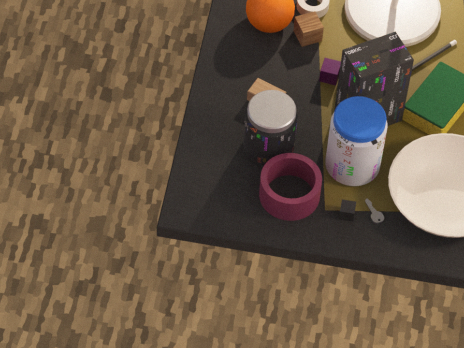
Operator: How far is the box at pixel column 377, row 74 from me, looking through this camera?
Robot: Roughly 2.56 metres
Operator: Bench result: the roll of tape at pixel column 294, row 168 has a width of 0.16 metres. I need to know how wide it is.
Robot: 0.16 metres
